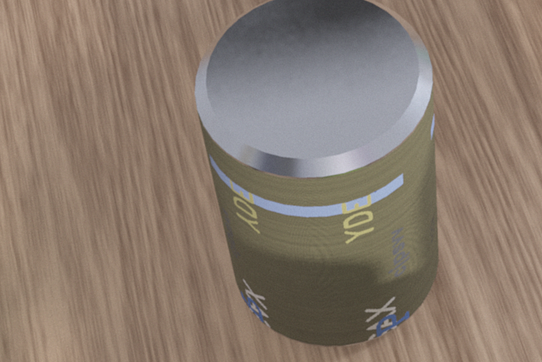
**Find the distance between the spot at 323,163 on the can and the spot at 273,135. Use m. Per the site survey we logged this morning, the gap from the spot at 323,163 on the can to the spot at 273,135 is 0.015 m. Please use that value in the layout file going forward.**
Straight line: 0.015 meters.

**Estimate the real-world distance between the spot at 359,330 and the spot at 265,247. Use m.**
0.045 meters

